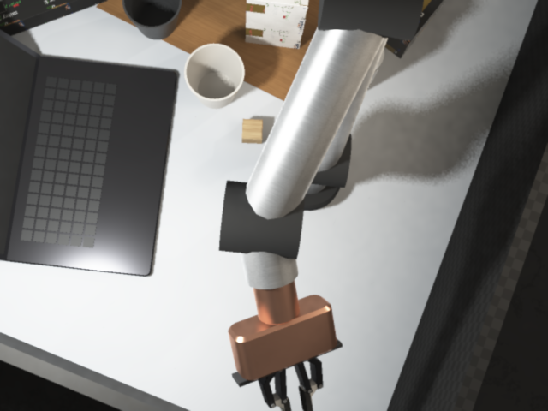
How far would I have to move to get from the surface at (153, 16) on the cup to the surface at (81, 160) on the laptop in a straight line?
26.5 centimeters
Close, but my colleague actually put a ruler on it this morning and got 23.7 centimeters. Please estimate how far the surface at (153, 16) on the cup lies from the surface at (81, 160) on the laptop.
23.7 centimeters
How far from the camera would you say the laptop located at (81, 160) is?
115.4 centimeters
